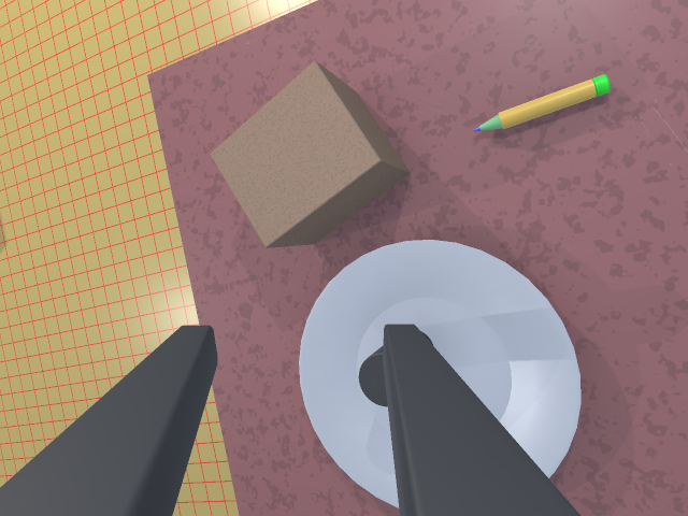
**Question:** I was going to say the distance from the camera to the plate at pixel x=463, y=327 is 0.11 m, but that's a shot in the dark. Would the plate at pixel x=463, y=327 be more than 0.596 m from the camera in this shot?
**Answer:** No.

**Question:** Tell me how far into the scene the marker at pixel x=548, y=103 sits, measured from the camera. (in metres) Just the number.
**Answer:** 0.363

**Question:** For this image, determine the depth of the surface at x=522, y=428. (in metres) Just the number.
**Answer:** 0.386

